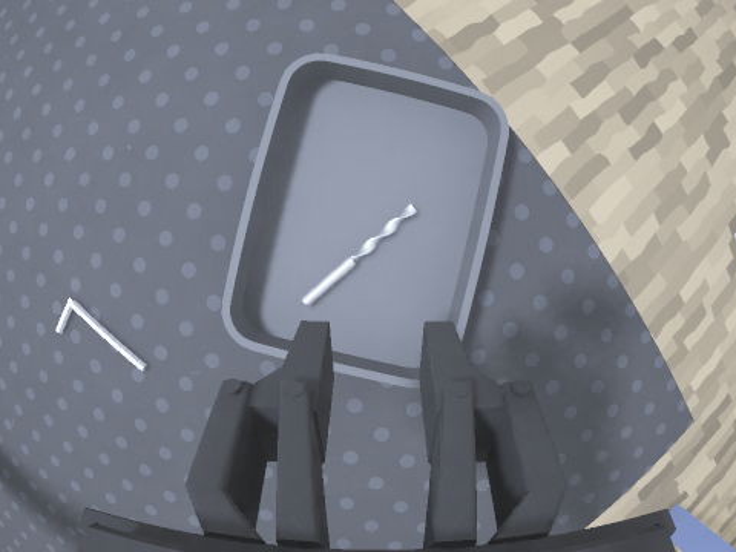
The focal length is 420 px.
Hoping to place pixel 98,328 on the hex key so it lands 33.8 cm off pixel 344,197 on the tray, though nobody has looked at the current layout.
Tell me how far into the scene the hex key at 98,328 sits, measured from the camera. 24.1 cm.
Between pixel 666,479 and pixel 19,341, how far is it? 193.4 cm.
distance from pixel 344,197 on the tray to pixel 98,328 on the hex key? 18.8 cm.
